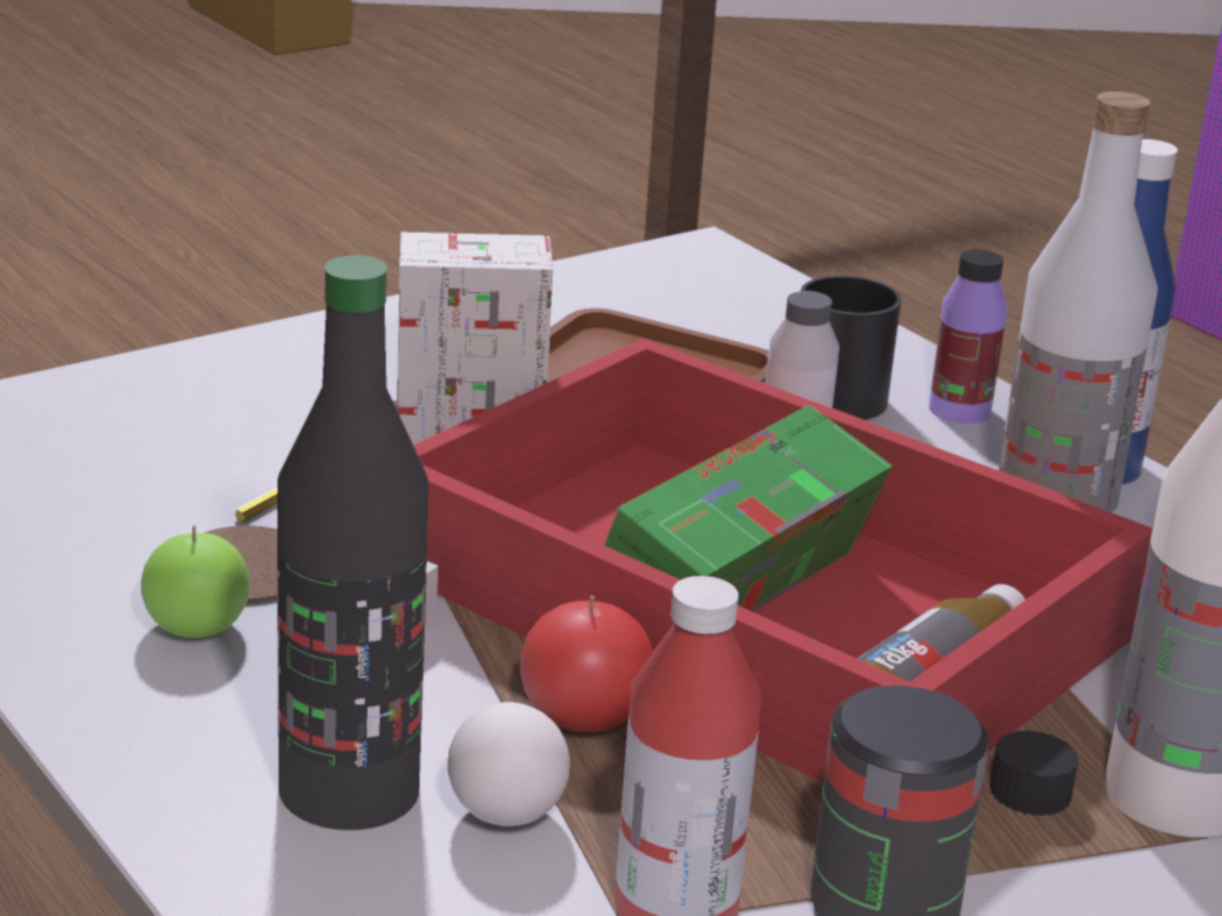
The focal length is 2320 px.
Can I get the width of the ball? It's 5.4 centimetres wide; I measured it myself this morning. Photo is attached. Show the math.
Real size = 5.4 cm (from the question)
So the width is 5.4 cm.
